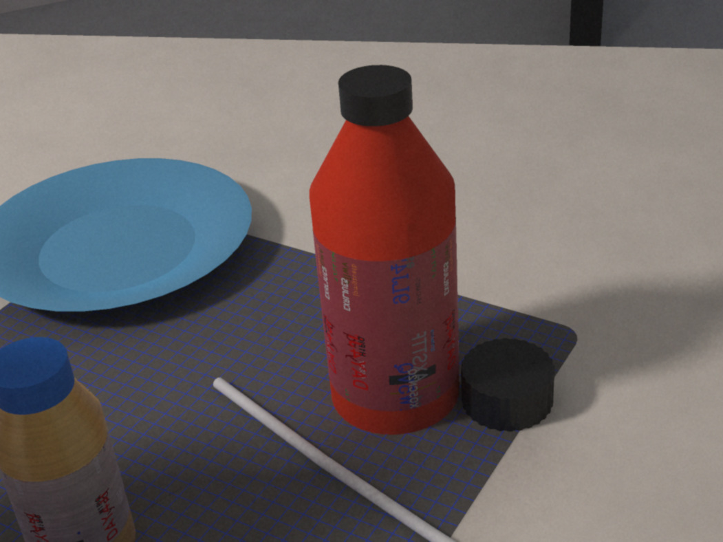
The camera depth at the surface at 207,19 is 3.172 m.
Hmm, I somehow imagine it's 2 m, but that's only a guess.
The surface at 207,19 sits 3.172 m from the camera.
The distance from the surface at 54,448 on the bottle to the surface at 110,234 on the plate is 0.268 m.
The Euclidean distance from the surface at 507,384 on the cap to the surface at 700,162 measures 0.274 m.
